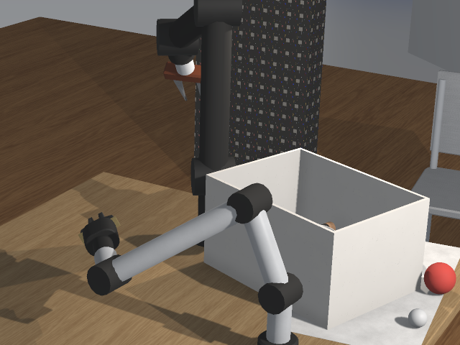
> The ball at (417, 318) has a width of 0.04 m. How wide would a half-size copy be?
0.02 m
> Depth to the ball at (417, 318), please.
2.29 m
